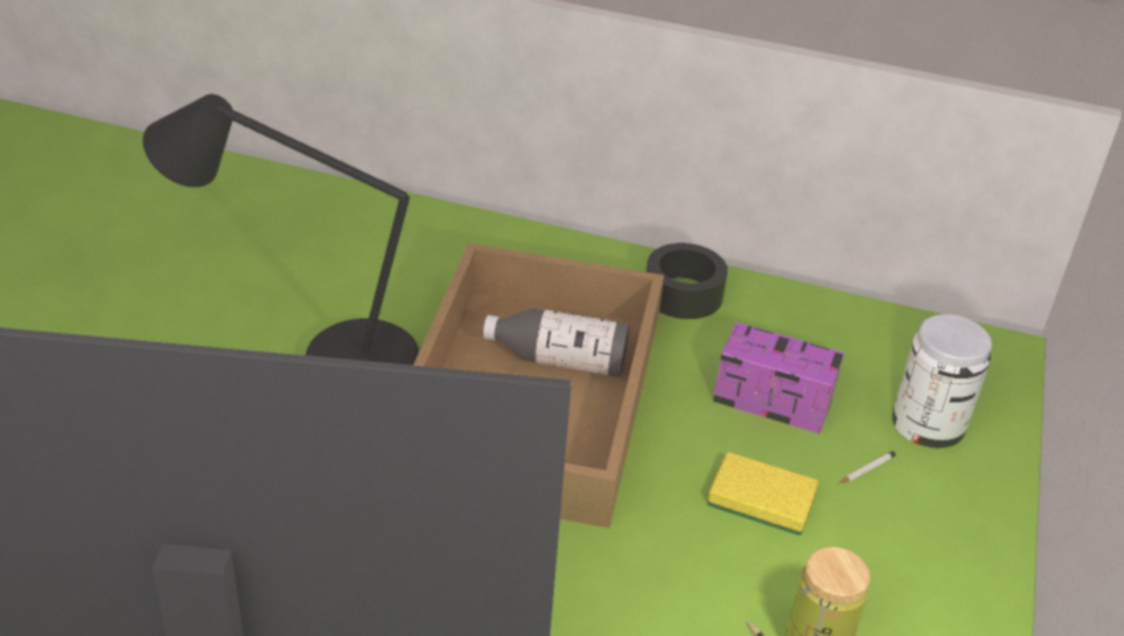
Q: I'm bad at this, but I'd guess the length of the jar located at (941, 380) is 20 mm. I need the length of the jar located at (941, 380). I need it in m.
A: Approximately 0.16 meters.
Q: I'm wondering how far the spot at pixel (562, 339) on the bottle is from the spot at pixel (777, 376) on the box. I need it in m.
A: Approximately 0.26 meters.
